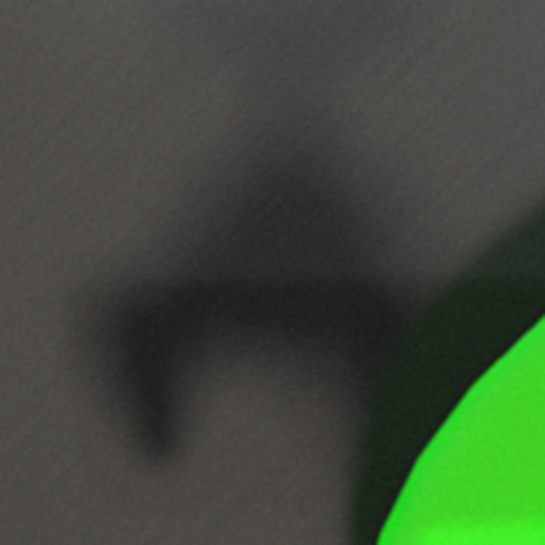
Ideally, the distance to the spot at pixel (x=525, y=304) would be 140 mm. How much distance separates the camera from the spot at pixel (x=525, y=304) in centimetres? 13
